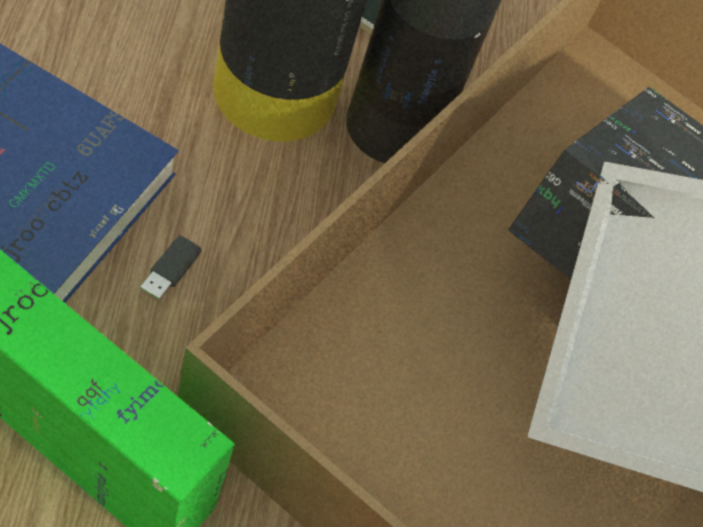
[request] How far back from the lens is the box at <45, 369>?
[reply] ~20.3in.
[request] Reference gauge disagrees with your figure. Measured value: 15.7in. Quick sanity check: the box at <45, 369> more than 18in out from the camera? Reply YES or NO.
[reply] NO.
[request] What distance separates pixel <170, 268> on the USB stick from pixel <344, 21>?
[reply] ~4.9in.
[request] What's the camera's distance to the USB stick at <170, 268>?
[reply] ~19.6in.
